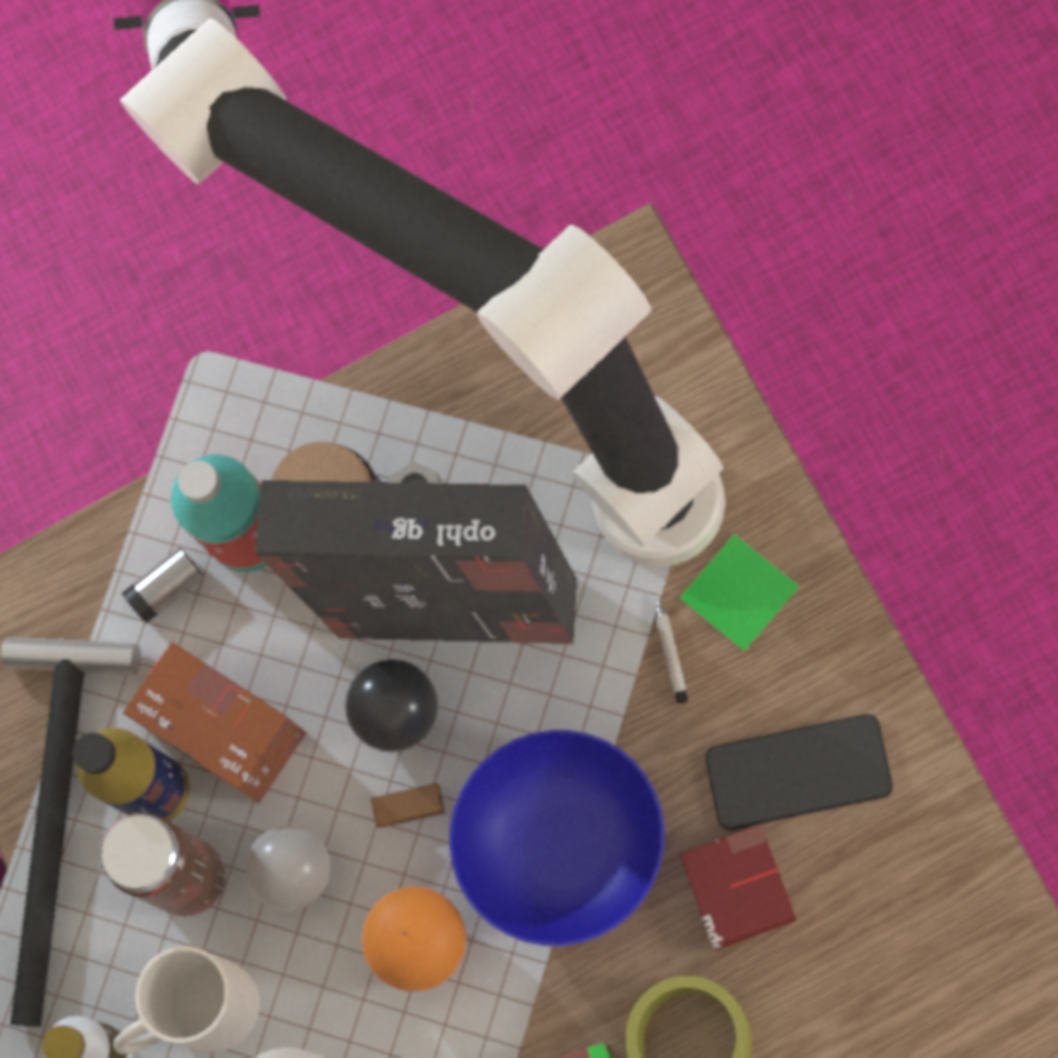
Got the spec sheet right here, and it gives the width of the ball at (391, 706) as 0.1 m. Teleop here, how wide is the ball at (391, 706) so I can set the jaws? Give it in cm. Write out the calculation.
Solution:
True size ≈ 10.0 cm (as stated)
There's nothing to calculate: the width is 10.0 cm.
